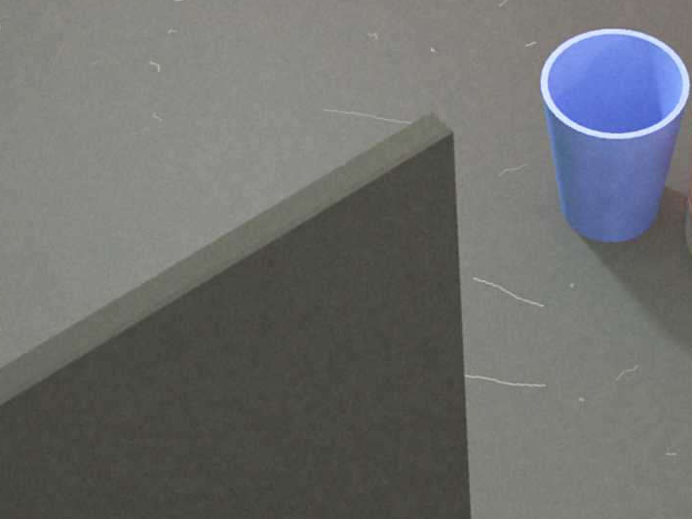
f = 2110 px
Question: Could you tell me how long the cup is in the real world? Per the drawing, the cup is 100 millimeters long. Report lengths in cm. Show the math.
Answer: Physical size = 10.0 cm (your figure)
Answer: 10.0 cm
